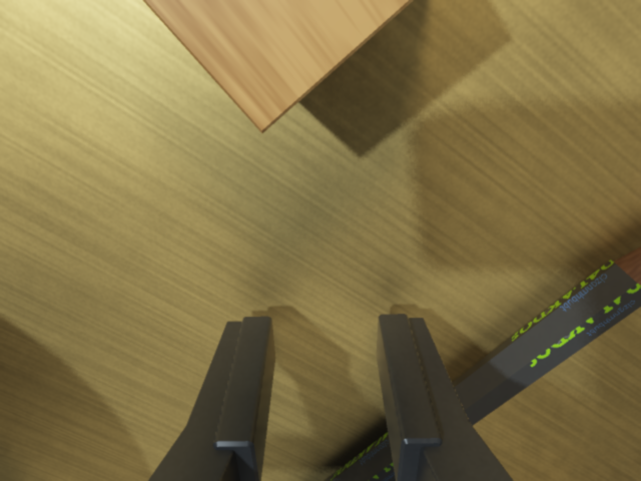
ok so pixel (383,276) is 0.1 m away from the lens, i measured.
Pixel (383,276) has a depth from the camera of 0.1 m.
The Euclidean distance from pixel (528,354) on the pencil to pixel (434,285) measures 0.025 m.
